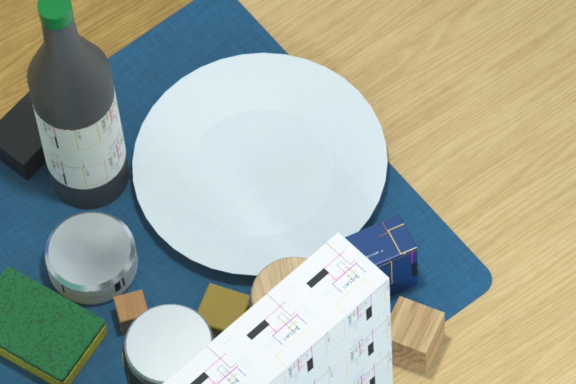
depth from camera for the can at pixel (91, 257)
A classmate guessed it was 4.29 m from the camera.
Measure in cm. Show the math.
Physical size ≈ 8.4 cm
Edge pixels: (46, 266), (135, 249)
Size in pixels = √((135 − 46)² + (266 − 249)²) = 91 px
Focal length ≈ 3020 px
Distance from the camera = focal length × physical size ÷ size in pixels = 3020 × 8.4 ÷ 91 = 278.8 cm
